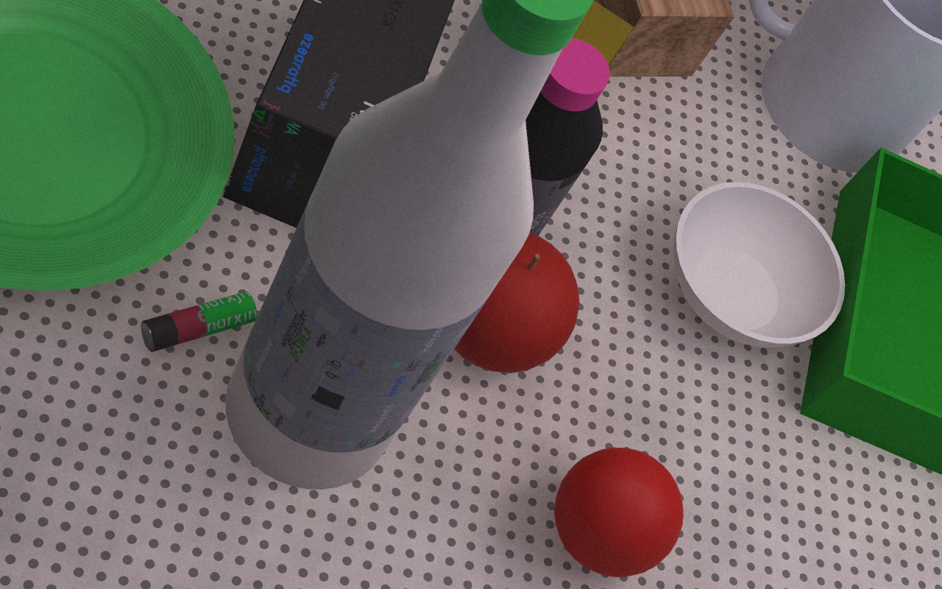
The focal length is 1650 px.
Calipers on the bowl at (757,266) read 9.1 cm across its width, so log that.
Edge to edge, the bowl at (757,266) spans 9.1 cm.
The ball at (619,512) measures 5.5 cm across.
